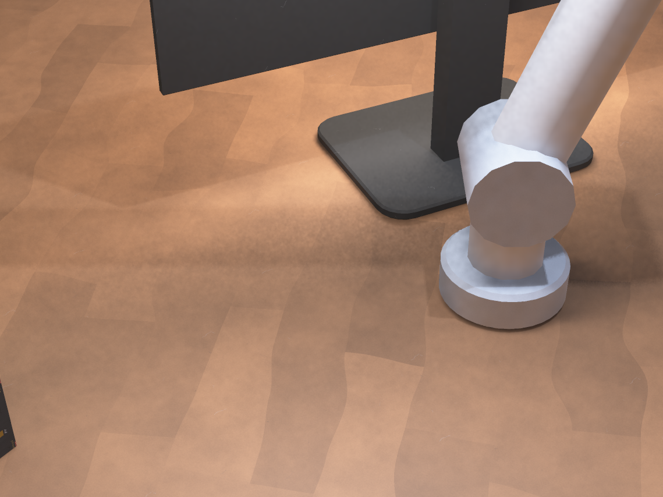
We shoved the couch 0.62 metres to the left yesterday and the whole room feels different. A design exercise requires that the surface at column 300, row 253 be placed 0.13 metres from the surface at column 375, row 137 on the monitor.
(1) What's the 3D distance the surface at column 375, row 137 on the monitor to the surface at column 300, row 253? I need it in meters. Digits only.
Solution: 0.174
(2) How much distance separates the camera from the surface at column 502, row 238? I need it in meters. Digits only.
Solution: 0.869
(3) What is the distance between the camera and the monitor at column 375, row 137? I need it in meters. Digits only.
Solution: 1.113
